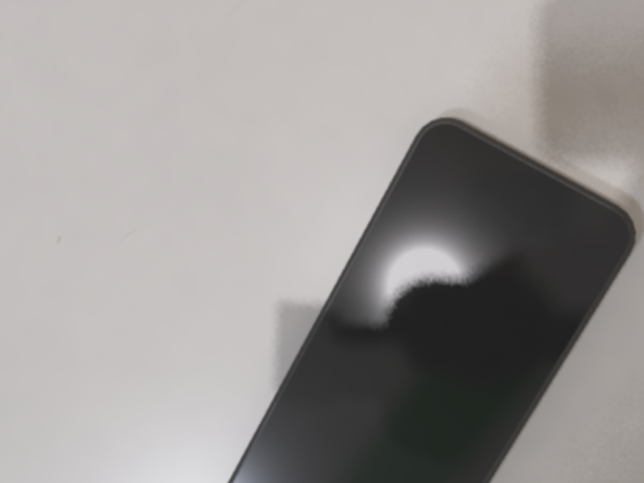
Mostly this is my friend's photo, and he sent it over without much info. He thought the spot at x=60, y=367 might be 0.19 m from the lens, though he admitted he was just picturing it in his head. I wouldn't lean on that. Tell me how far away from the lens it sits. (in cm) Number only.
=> 26.5
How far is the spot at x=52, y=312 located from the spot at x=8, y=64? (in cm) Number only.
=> 8.5
